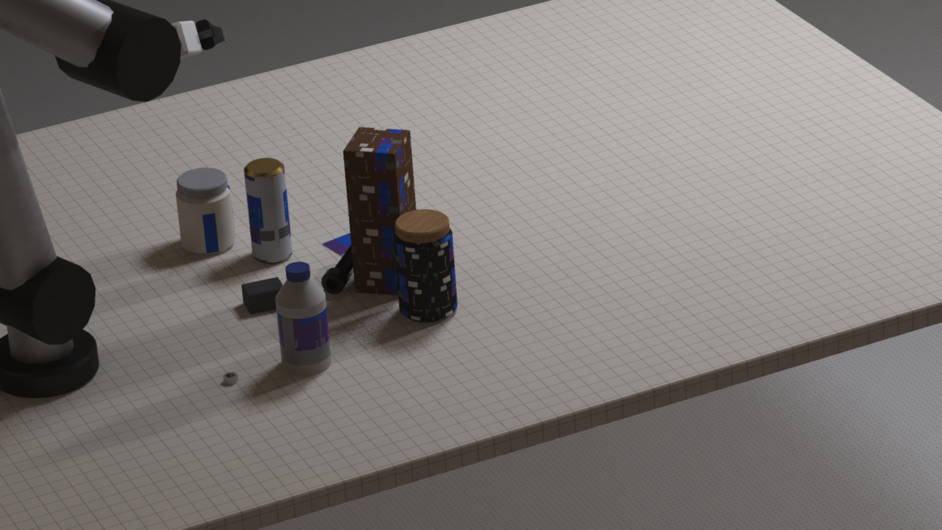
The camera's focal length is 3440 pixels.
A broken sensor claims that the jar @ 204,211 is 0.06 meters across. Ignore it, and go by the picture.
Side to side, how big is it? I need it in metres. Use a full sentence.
The span of the jar @ 204,211 from edge to edge is 0.07 meters.
